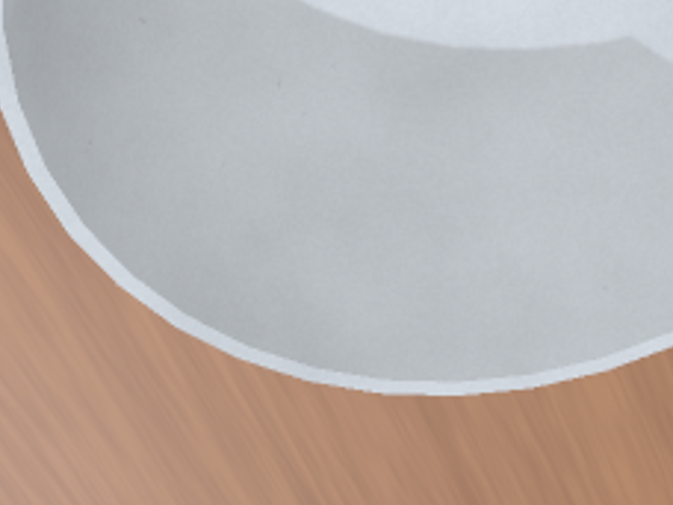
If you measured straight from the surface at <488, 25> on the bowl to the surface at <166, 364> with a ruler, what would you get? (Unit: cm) ~9.4 centimetres
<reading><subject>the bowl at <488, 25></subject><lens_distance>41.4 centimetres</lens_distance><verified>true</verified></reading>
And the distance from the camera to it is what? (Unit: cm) 41.4 centimetres
